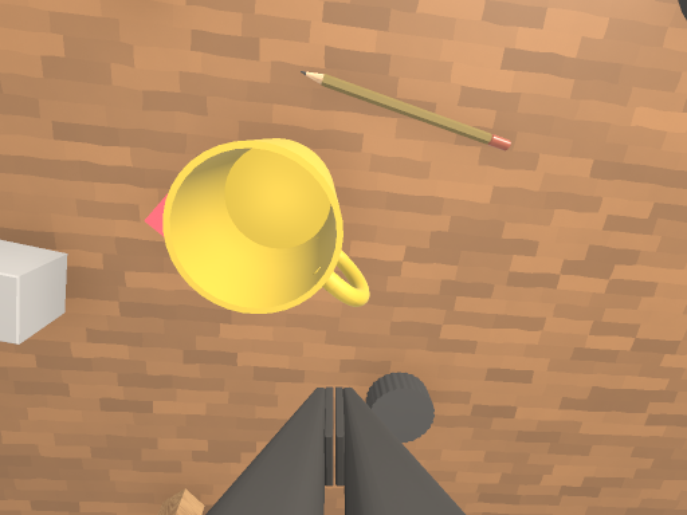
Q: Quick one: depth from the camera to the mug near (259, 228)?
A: 27 cm
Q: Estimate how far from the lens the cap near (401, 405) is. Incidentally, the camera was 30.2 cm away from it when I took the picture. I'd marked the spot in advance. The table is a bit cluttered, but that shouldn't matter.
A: 30.2 cm
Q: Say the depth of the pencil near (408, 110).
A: 24.9 cm
